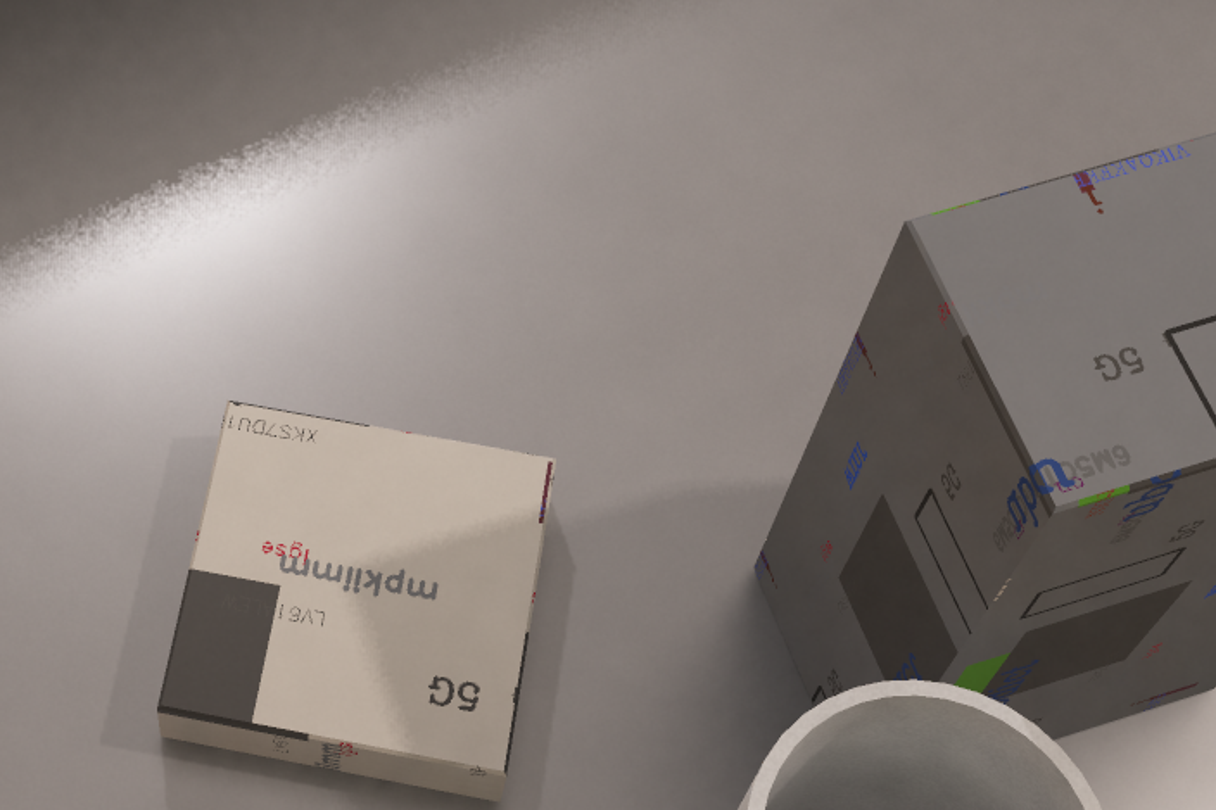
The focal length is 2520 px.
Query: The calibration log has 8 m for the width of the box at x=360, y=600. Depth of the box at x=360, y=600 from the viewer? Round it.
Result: 57 cm
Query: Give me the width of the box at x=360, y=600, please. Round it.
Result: That 8 m doesn't fit this picture. I'd estimate 8 cm.
